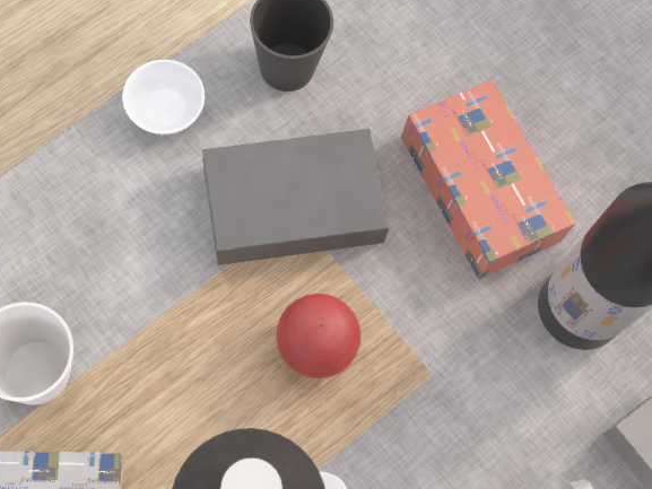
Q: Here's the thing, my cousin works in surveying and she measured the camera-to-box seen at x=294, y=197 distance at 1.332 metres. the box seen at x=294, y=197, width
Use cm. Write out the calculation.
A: Distance from the camera ≈ 133.2 cm (from the question)
Edges: (288, 139), (303, 253)
Apparent span = sqrt((303 - 288)^2 + (253 - 139)^2) = 115 px
Focal length ≈ 1200 px
True span = distance from the camera * apparent span / focal length = 133.2 * 115 / 1200 = 12.8 cm
